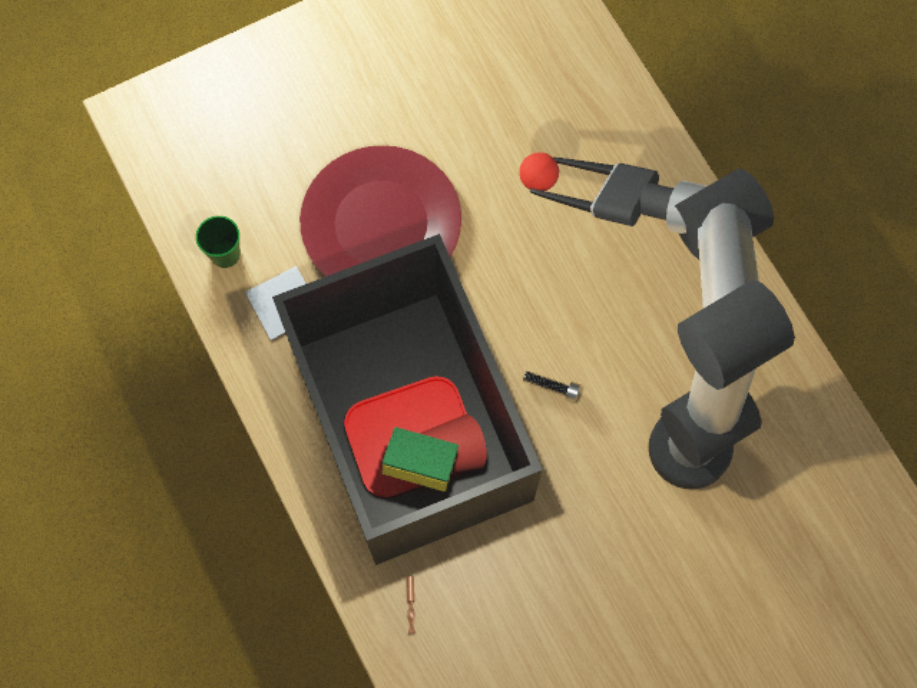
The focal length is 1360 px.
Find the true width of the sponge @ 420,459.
0.1 m.
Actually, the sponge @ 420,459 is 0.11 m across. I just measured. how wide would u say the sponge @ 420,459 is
0.11 m.
